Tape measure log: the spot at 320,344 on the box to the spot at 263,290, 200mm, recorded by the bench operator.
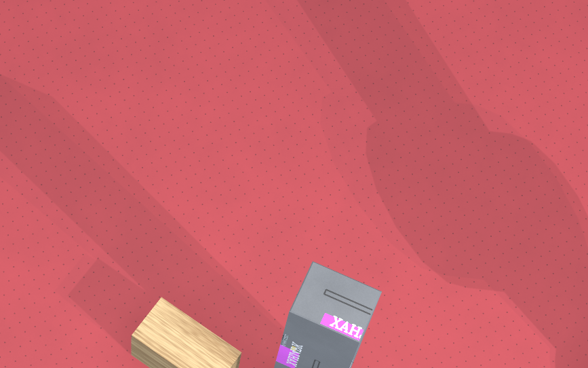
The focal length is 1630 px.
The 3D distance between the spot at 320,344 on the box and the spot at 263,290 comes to 200mm.
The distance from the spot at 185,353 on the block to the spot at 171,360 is 11mm.
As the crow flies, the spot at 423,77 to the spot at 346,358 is 357mm.
